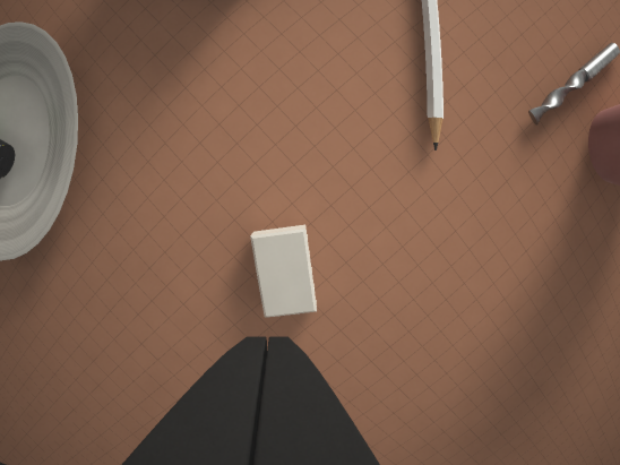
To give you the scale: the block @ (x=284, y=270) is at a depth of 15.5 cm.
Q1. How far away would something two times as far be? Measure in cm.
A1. That would be 31 centimetres.

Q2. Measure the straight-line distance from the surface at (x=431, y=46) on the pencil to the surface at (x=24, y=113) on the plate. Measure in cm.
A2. The 3D distance between the surface at (x=431, y=46) on the pencil and the surface at (x=24, y=113) on the plate comes to 20.8 centimetres.

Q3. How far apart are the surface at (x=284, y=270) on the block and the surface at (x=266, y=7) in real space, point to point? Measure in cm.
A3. Measured in 3D, the distance from the surface at (x=284, y=270) on the block to the surface at (x=266, y=7) is 11.9 centimetres.

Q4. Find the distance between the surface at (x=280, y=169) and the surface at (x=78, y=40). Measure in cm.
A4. The direct distance between the surface at (x=280, y=169) and the surface at (x=78, y=40) works out to 12.8 centimetres.

